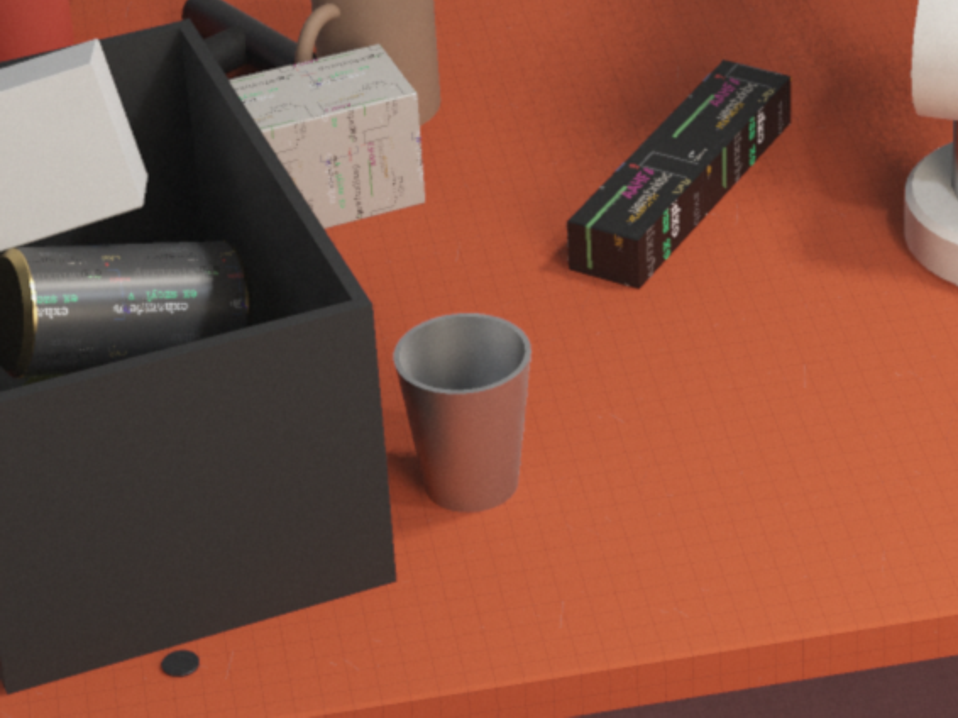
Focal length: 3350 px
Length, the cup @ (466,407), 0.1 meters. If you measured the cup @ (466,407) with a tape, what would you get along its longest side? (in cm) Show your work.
True size = 10.0 cm (as stated)
No estimate is needed, so the answer is 10.0 cm.
